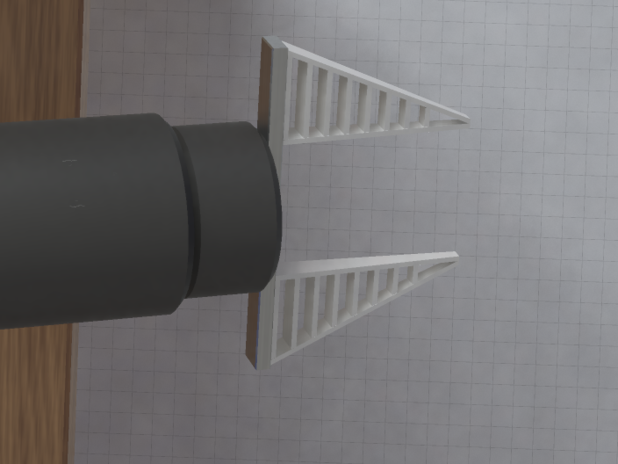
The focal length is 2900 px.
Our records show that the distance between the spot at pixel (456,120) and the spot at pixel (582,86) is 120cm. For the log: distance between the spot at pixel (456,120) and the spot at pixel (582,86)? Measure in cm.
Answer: It comes to 120cm.
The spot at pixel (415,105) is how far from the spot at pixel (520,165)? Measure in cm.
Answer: Straight line: 10cm.
